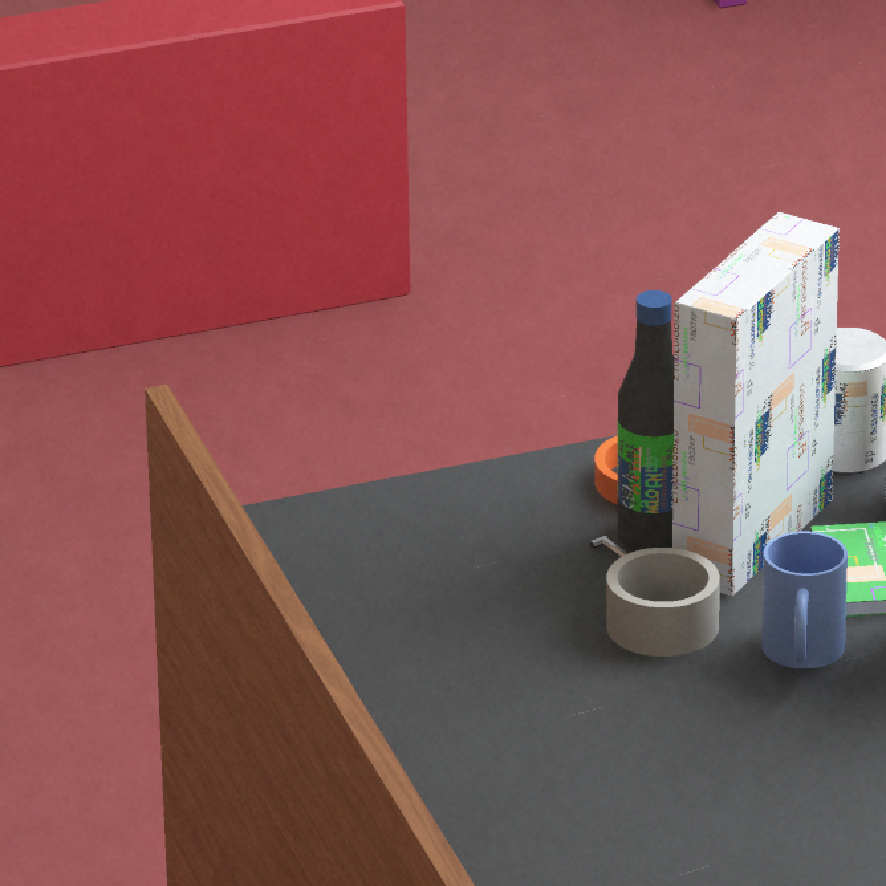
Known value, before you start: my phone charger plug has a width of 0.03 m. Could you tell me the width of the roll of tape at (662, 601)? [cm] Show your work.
Depth ≈ 488.2 cm
Endpoints: (606, 602), (718, 602)
Apparent size = 718 - 606 = 112 px
Focal length ≈ 5910 px
Actual size = depth × apparent size / focal length = 488.2 × 112 / 5910 = 9.3 cm
